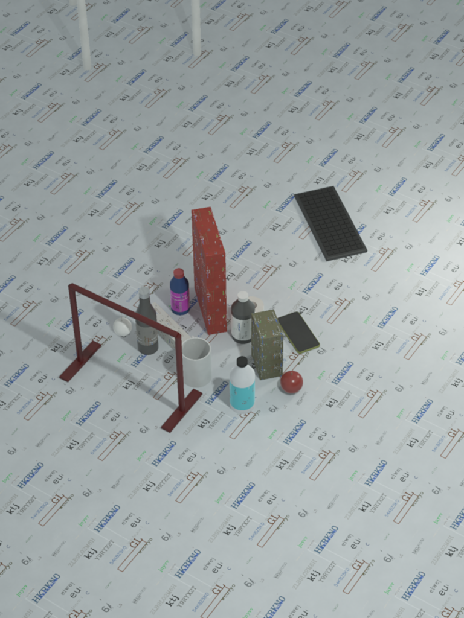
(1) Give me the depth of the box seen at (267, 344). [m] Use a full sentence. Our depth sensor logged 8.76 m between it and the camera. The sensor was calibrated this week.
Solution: Relative to the camera, the box seen at (267, 344) sits at a depth of 8.76 m.
